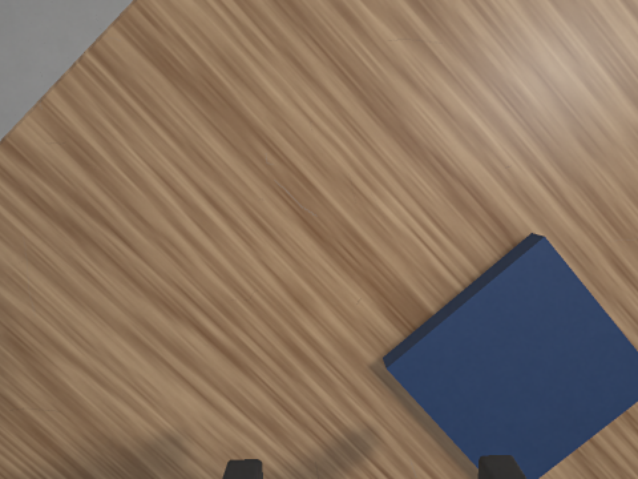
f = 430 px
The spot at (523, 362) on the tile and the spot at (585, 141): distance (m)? 0.08 m
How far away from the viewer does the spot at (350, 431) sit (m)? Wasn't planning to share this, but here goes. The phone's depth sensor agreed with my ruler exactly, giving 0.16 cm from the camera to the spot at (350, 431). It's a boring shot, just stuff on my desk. I think there's been a mix-up: it looks like 0.16 m, not 0.16 cm.
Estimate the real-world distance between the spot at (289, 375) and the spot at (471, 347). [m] 0.06 m
